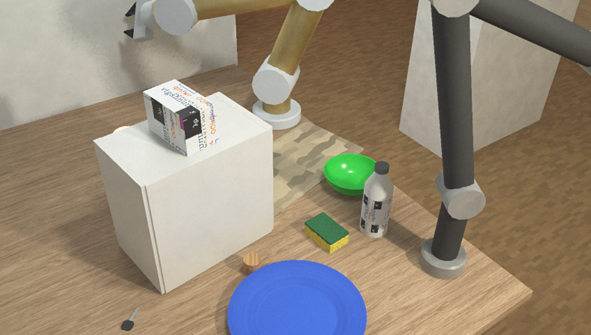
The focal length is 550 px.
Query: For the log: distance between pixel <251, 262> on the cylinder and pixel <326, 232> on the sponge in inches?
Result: ~7 inches
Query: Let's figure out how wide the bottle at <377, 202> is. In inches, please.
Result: ~2.3 inches
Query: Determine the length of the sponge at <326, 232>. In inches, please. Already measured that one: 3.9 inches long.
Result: 3.9 inches
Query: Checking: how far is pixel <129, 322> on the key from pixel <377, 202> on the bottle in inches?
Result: ~23.4 inches
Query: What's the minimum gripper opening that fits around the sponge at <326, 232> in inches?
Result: ~2.7 inches
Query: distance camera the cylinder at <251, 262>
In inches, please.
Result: ~47.5 inches
